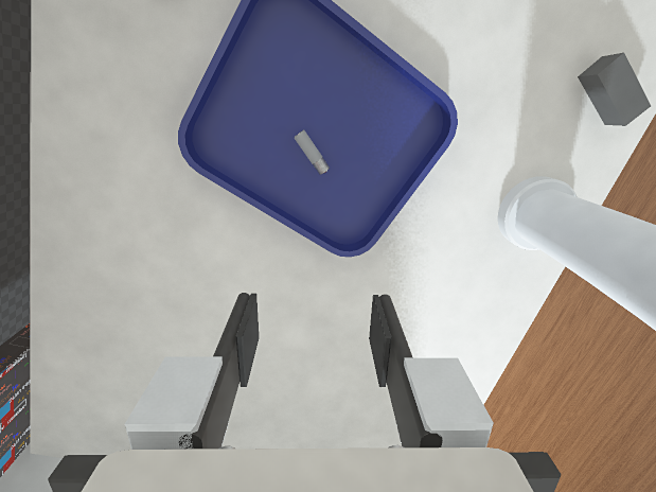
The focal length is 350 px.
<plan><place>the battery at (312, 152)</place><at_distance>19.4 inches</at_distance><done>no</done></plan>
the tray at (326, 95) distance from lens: 14.6 inches
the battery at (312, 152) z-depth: 14.9 inches
